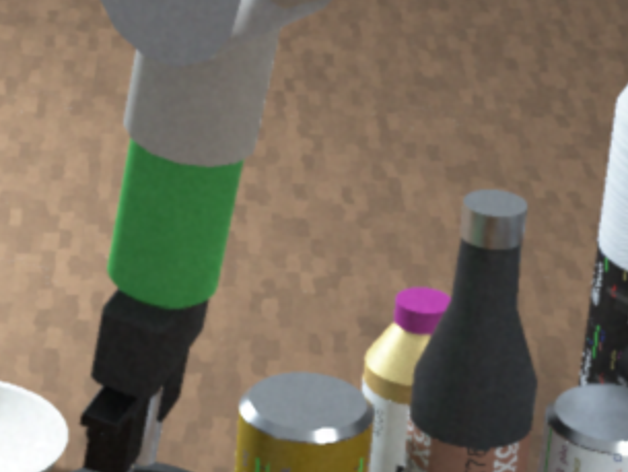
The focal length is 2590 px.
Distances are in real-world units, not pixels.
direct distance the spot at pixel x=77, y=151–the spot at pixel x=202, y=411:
0.37 meters.
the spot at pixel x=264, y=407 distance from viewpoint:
1.25 meters.
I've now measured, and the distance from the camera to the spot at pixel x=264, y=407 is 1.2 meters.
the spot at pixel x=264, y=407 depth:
1.2 meters.
